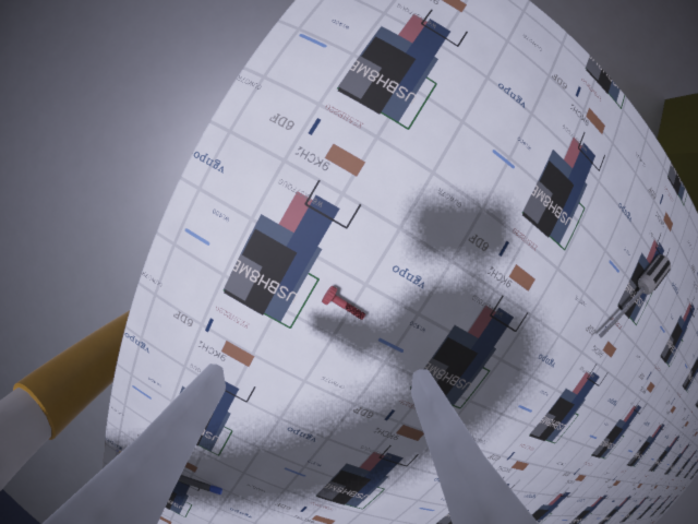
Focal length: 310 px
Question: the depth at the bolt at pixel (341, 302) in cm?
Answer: roughly 22.2 centimeters

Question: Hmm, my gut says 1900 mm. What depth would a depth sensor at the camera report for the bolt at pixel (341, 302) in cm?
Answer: roughly 22.2 centimeters

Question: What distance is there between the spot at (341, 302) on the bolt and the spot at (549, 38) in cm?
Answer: roughly 30 centimeters

